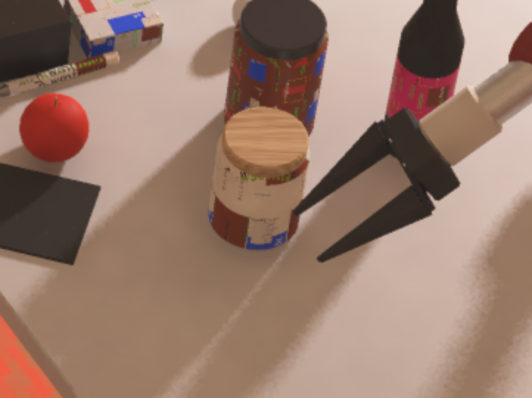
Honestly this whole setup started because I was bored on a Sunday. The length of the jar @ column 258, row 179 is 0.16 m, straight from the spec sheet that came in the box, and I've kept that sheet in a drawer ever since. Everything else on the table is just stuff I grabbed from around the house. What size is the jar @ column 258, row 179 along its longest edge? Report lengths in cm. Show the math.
Real size ≈ 16.0 cm (from the question)
Answer: 16.0 cm
